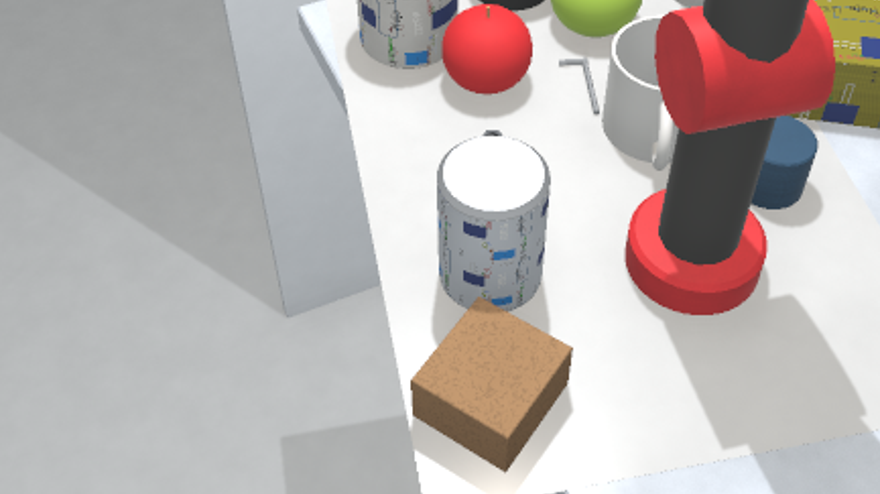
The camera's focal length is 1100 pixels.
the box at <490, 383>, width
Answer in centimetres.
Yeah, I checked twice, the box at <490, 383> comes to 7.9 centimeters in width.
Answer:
7.9 centimeters wide.
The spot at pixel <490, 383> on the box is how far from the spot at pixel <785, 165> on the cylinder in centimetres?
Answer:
Straight line: 28 centimeters.
